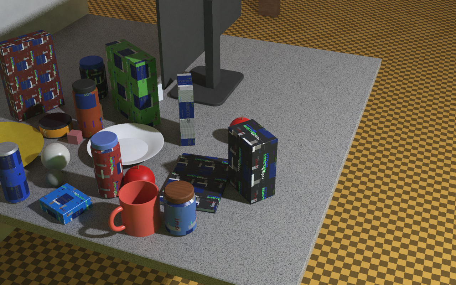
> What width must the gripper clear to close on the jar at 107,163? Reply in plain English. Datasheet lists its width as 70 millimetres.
70 millimetres
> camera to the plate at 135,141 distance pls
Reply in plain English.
1672 millimetres from the camera.
